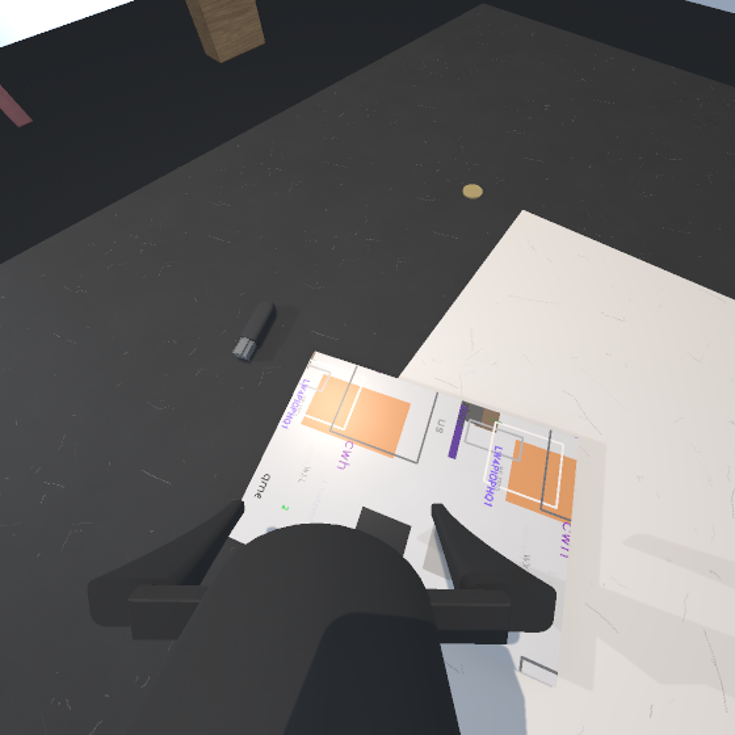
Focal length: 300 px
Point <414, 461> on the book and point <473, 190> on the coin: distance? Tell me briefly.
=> Just about 0.293 metres.
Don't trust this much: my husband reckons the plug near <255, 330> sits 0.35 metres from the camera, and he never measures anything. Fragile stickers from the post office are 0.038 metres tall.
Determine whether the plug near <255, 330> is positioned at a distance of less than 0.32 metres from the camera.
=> Yes
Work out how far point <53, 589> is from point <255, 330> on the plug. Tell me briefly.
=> Roughly 0.209 metres in a straight line.
